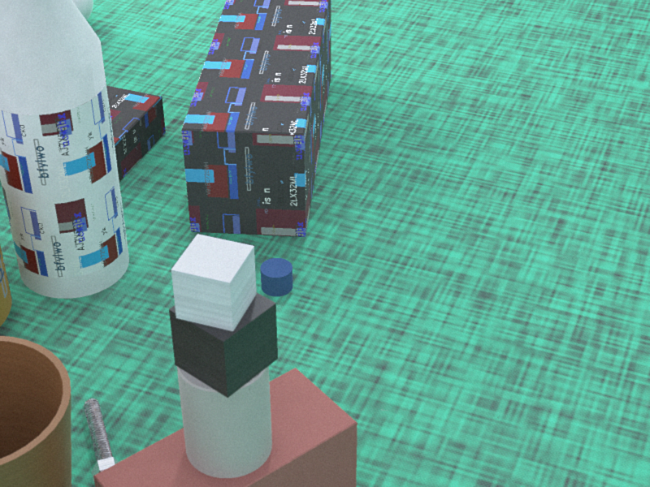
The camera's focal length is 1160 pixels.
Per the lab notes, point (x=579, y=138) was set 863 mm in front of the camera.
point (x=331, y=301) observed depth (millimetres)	713
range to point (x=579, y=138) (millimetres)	863
